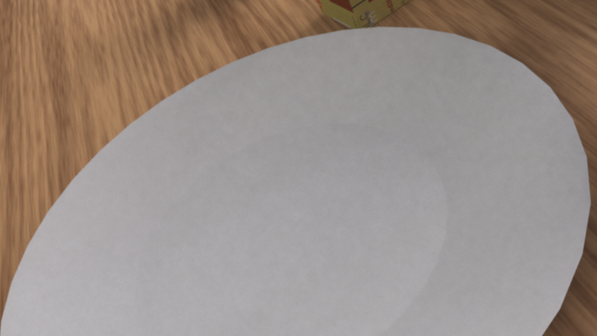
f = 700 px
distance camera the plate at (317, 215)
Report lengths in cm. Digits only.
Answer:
25.6
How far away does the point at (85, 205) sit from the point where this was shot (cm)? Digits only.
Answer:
29.3
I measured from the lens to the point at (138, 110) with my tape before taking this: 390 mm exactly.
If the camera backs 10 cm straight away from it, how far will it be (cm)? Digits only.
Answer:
49
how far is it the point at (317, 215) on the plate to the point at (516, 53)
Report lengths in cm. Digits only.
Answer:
11.7
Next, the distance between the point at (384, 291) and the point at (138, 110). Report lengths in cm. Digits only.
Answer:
20.8
